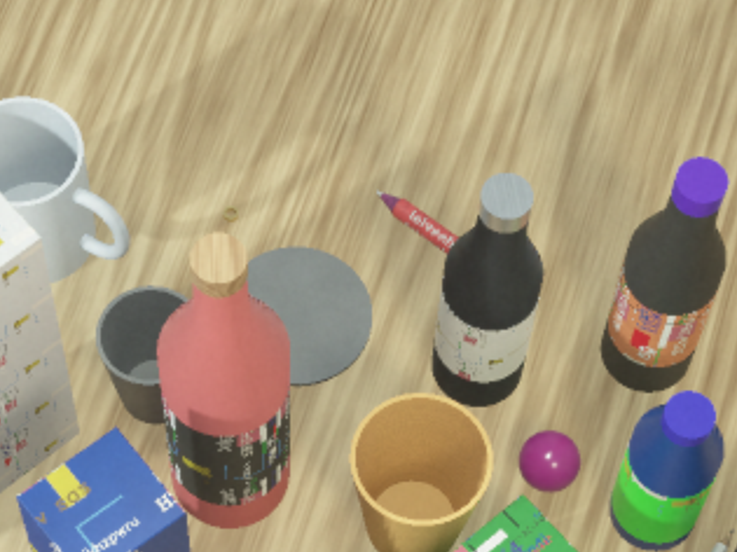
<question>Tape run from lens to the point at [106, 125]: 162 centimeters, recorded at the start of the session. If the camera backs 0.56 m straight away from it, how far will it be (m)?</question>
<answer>2.18 m</answer>
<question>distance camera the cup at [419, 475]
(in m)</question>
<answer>1.5 m</answer>
